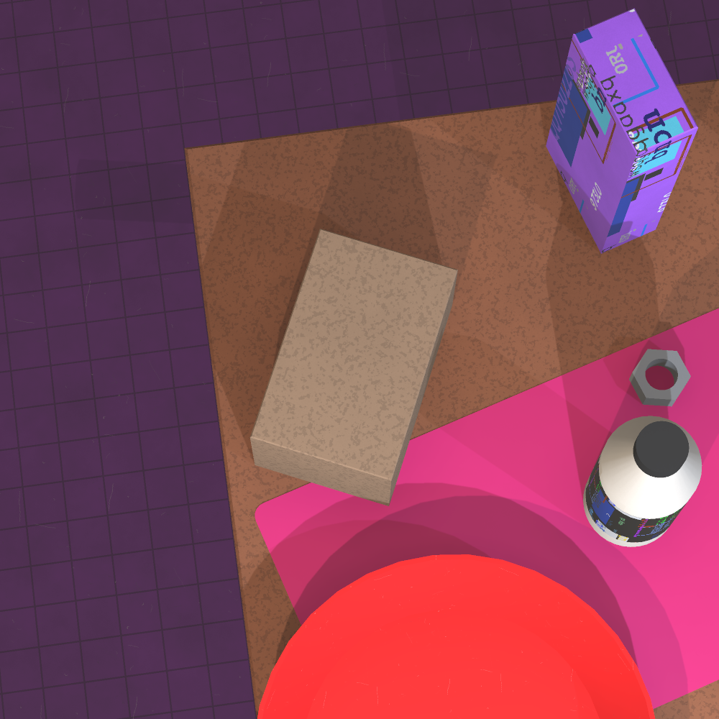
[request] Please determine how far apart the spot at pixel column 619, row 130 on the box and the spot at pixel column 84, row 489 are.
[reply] 1.03 metres
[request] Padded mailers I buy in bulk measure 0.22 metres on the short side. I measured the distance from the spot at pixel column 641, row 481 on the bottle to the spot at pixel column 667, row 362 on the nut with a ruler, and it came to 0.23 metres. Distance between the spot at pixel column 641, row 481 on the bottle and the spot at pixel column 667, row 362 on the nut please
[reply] 0.23 metres
